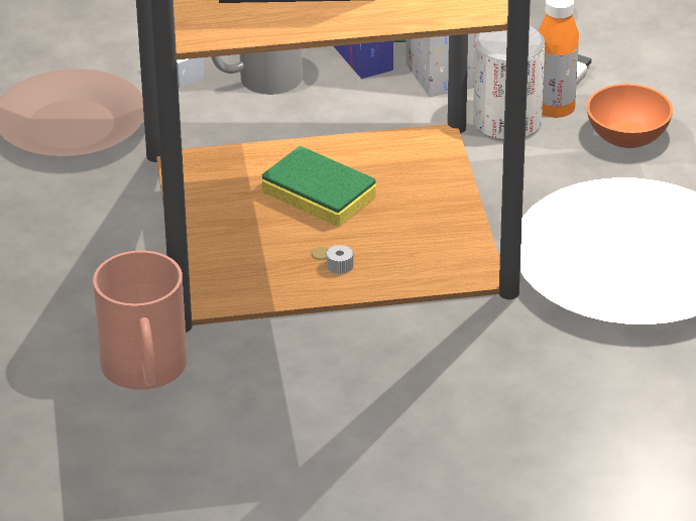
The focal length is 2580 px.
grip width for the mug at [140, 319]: 8 centimeters
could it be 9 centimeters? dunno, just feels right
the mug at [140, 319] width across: 8 centimeters
